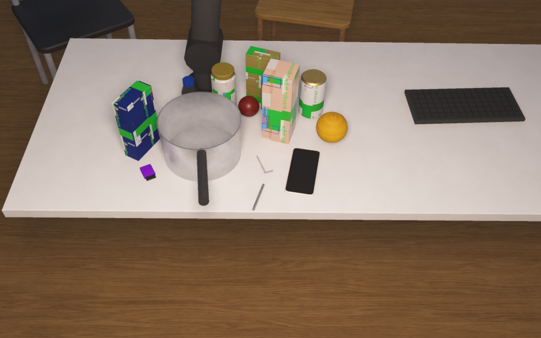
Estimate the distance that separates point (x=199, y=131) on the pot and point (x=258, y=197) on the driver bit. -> around 0.9 ft
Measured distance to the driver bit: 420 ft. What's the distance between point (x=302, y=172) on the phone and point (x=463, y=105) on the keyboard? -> around 1.7 ft
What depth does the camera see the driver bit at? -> Roughly 4.2 ft. The 420 ft figure must have the wrong number or unit.
